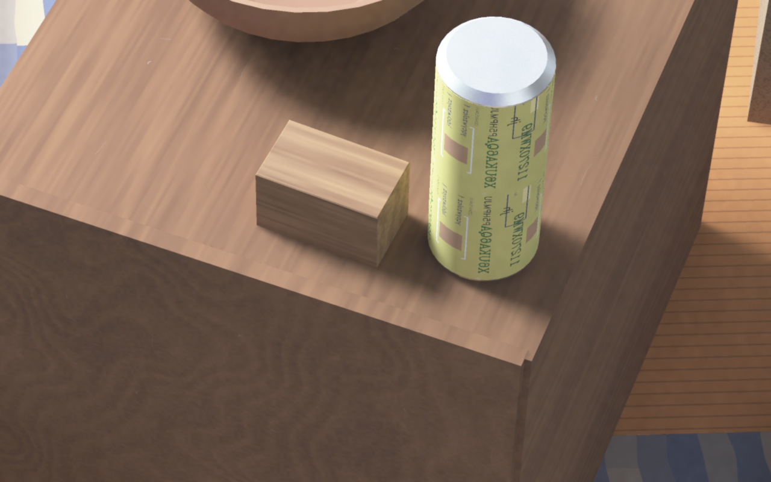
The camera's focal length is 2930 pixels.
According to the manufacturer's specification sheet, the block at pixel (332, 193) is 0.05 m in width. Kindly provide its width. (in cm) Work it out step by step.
True size ≈ 5.0 cm, as given
So the width is 5.0 cm.
